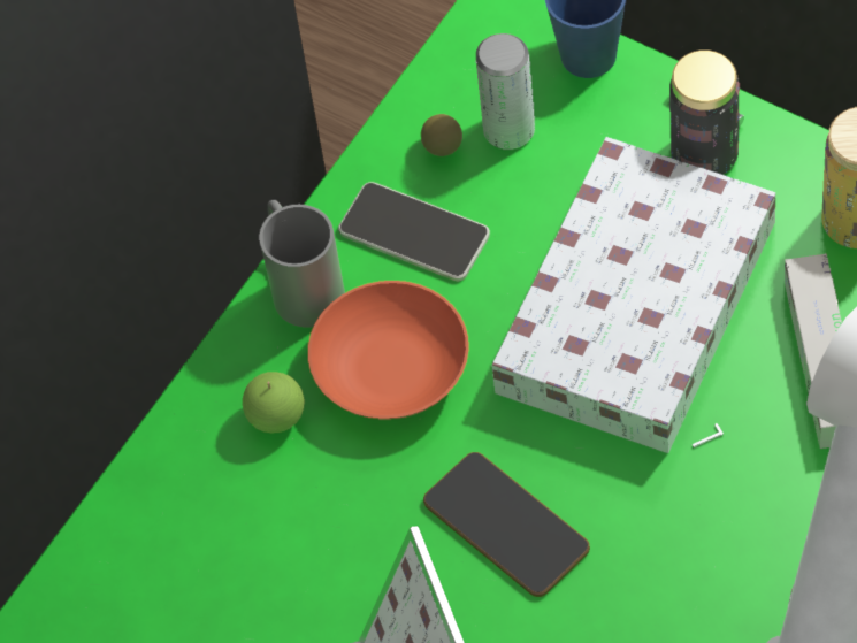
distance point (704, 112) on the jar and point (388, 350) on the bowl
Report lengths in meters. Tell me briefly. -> Estimated: 0.39 m.
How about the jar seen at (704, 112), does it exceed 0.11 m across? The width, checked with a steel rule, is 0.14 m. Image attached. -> Yes.
